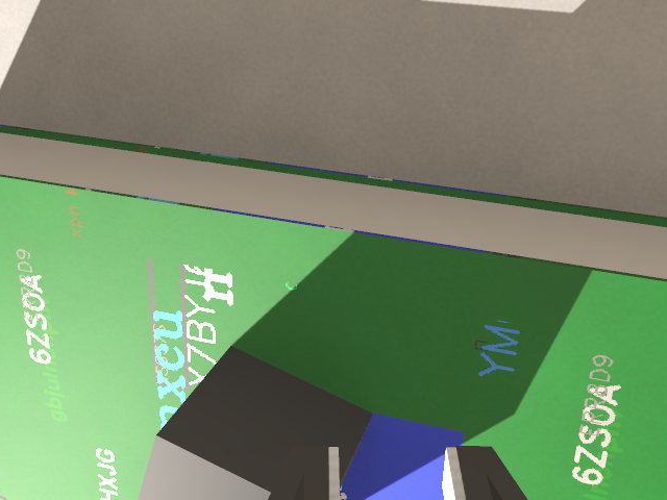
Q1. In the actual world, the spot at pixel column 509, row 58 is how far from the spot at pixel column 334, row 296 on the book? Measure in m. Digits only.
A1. 0.052

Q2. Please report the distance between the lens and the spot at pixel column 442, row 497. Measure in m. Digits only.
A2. 0.164

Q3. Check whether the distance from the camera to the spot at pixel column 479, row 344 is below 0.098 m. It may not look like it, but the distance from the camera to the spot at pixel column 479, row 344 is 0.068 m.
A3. Yes

